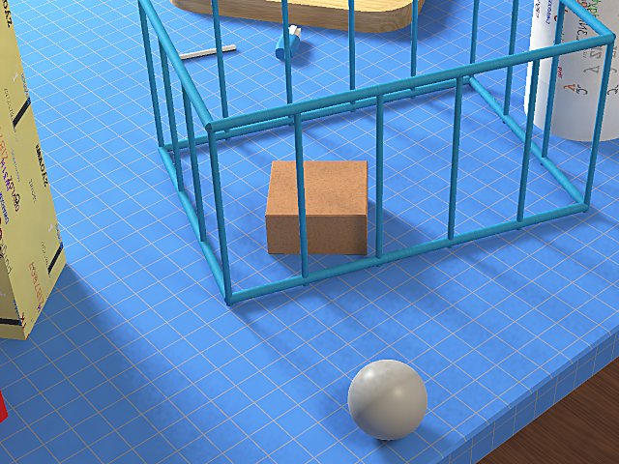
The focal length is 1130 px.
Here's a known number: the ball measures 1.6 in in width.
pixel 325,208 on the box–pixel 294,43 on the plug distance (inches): 9.8
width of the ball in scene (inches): 1.6
